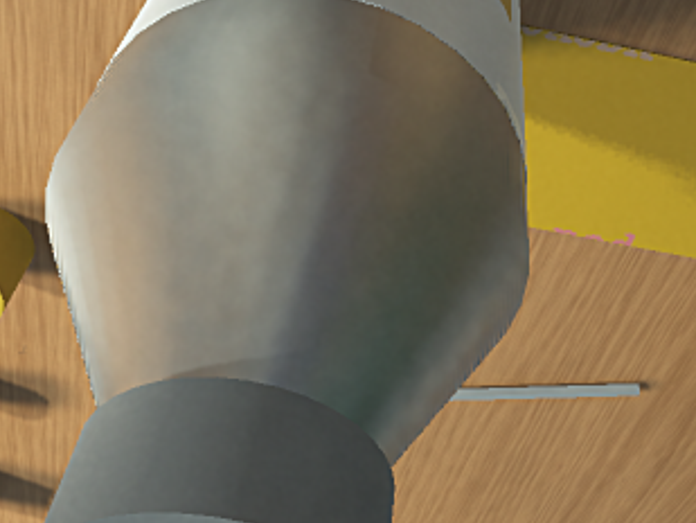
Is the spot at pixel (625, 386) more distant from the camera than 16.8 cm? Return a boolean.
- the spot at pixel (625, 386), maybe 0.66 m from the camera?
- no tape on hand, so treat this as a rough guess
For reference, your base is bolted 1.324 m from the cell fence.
True.
